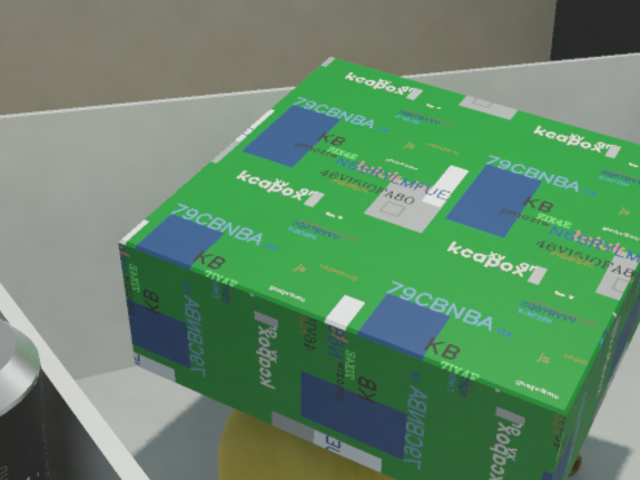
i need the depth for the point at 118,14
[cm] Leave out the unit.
305
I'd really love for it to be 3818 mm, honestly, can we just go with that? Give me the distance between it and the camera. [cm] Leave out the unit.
305
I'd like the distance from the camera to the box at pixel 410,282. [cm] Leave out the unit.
28.3
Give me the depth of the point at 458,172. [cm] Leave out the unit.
32.3
